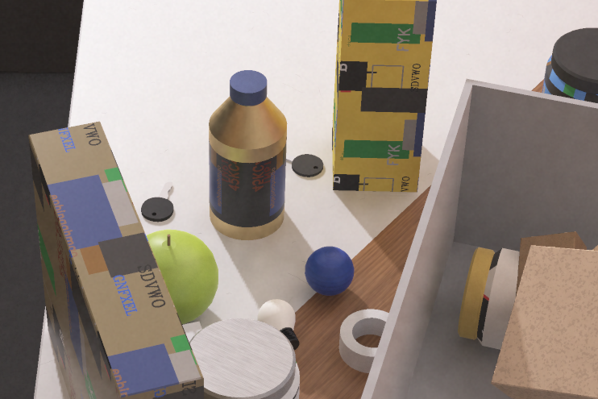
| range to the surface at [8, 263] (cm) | 233.4 |
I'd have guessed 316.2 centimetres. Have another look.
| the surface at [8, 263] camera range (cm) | 233.4 |
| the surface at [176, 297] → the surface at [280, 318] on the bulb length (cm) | 8.3 |
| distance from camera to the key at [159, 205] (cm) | 142.6 |
